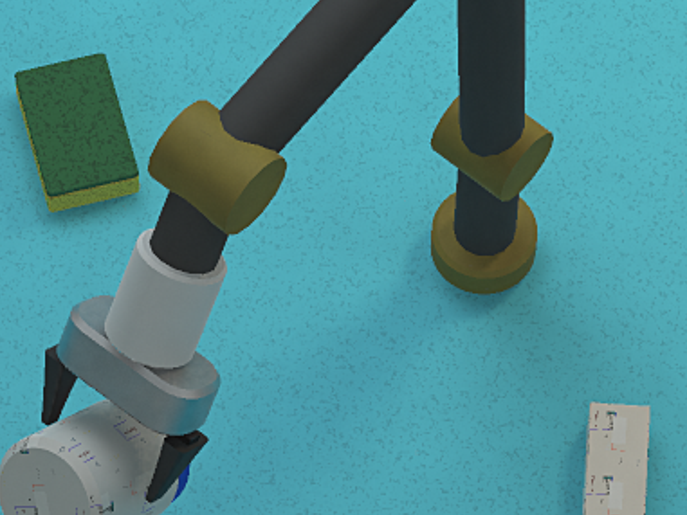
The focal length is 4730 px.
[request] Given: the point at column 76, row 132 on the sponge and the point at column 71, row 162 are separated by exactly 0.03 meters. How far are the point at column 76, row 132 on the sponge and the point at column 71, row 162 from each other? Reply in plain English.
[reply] It comes to 0.03 meters.
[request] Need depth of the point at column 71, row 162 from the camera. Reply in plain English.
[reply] It's 4.03 meters away.
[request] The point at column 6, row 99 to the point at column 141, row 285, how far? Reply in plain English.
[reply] It comes to 0.69 meters.
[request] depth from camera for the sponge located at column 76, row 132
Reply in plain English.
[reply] That's 4.04 meters.
